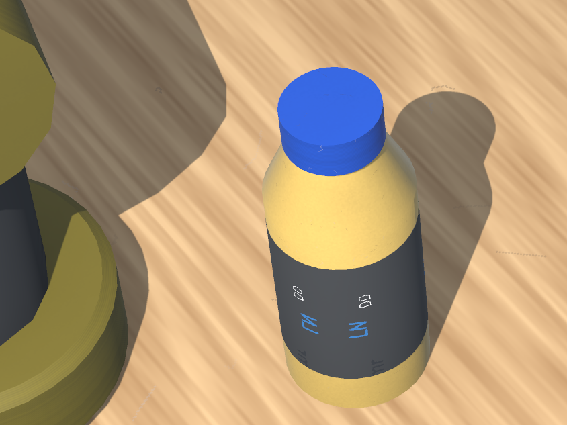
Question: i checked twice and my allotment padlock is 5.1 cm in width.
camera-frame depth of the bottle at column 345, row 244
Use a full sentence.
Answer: The range from the camera to the bottle at column 345, row 244 is 88.1 cm.

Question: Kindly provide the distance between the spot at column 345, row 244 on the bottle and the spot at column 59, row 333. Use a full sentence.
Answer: The distance from the spot at column 345, row 244 on the bottle to the spot at column 59, row 333 is 10 cm.

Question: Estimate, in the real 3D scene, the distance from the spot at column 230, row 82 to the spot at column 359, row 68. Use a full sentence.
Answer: Between the spot at column 230, row 82 and the spot at column 359, row 68, the distance is 4.4 cm.

